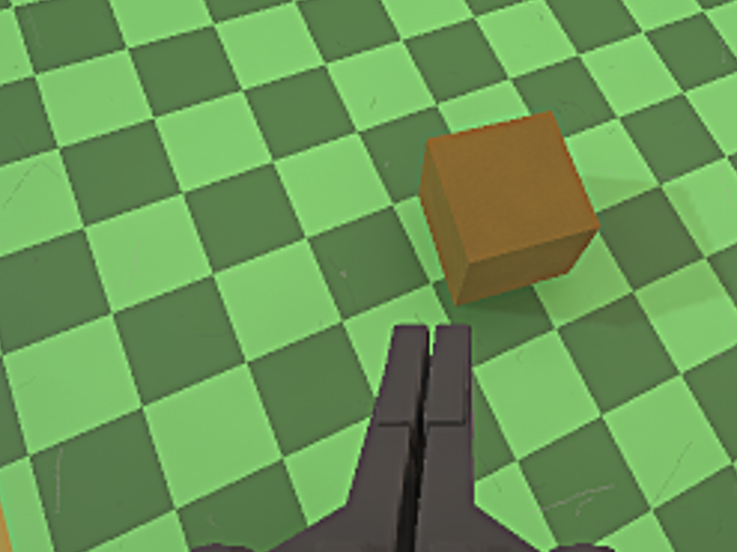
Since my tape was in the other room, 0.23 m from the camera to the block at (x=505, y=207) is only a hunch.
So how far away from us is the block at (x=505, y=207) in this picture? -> ~0.199 m
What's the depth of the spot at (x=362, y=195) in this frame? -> ~0.241 m
